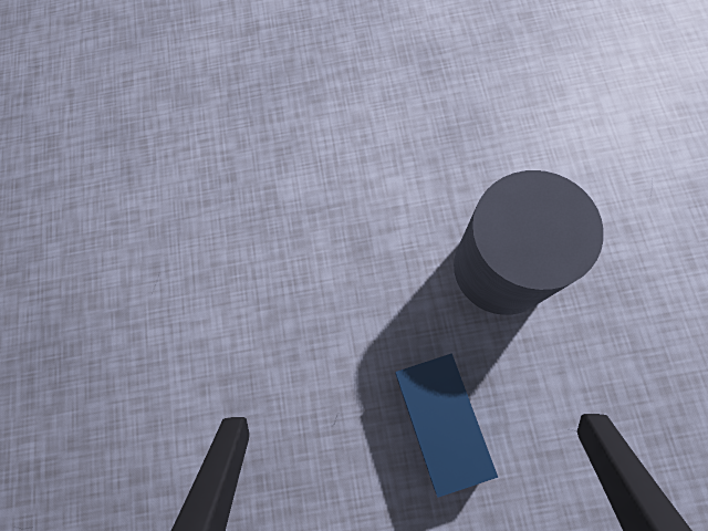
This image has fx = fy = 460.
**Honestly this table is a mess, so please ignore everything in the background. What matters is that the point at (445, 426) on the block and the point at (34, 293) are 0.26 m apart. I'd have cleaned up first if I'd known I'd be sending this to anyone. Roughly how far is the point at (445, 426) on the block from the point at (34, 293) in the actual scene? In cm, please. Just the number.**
26

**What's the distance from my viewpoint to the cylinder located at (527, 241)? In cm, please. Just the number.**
20.4

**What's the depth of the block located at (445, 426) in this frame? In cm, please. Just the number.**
22.8

